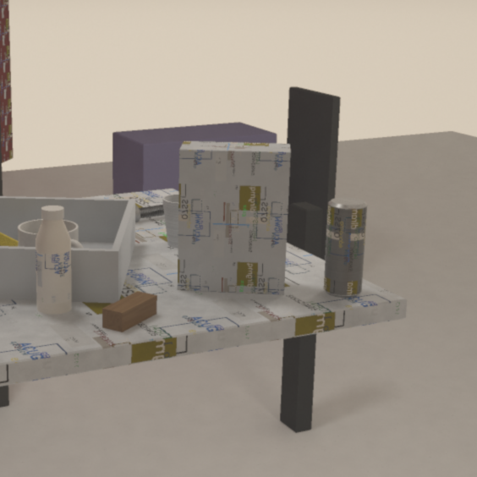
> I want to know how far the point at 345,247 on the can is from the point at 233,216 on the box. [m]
0.16
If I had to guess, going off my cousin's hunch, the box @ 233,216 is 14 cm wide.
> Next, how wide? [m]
0.15
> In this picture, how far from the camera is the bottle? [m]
1.43
